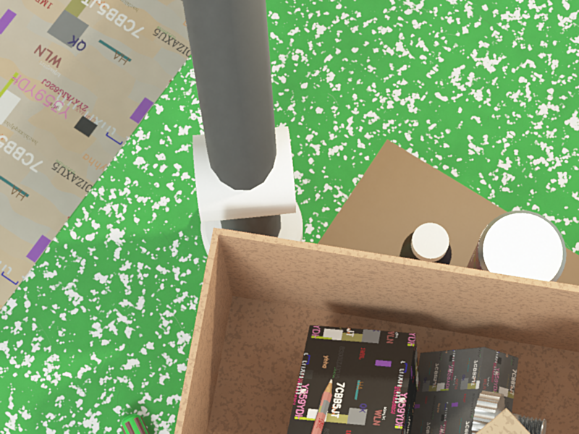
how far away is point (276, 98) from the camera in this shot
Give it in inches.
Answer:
53.5 in.
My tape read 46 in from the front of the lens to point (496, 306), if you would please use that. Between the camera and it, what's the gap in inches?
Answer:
46 in.
